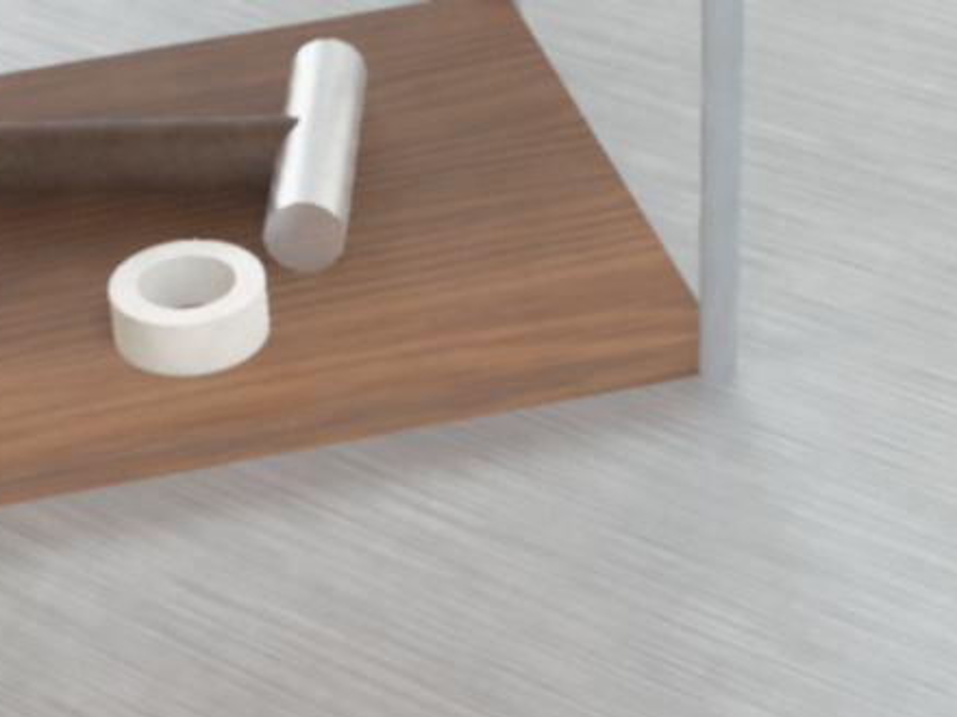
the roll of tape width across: 1.9 in
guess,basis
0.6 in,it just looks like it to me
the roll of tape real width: 1.9 in
